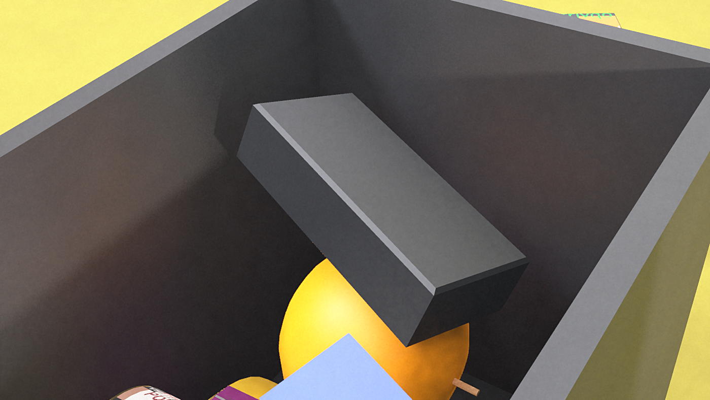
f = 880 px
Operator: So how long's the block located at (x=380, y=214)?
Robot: 113 mm
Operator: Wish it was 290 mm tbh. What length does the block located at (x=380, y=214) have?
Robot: 113 mm
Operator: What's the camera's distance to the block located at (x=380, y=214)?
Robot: 298 mm
